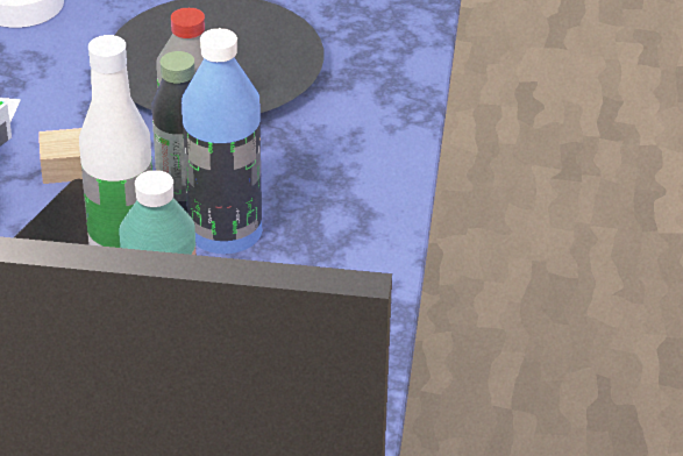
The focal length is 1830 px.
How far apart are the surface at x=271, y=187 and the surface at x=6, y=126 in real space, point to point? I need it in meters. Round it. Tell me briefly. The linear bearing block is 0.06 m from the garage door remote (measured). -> About 0.3 m apart.
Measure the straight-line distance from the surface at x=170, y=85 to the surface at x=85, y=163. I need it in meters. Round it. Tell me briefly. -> Somewhere around 0.1 m.
